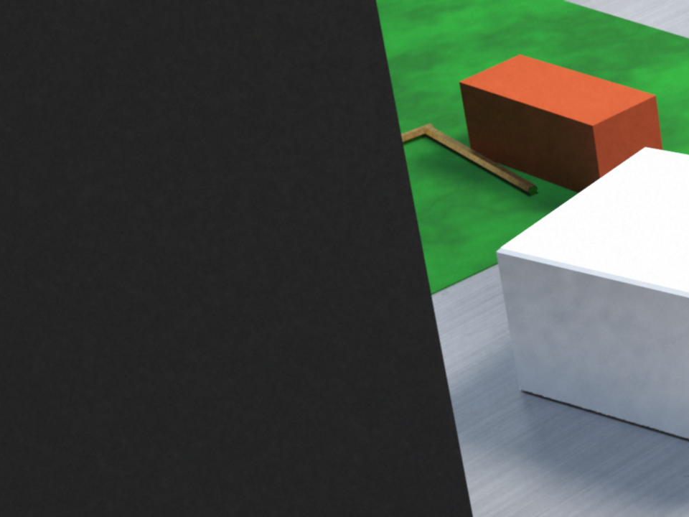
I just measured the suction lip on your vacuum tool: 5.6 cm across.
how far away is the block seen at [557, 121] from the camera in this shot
52 cm
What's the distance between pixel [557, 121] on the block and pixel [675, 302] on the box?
13.2 cm
